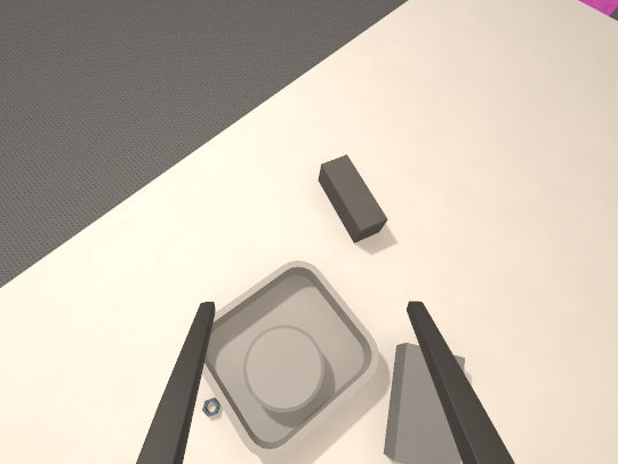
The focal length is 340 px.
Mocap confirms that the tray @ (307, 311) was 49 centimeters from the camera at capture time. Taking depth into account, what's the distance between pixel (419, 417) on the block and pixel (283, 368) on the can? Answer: 17.3 centimeters
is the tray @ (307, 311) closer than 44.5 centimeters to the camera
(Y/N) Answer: N
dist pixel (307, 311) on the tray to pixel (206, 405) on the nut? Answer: I get 17.9 centimeters.
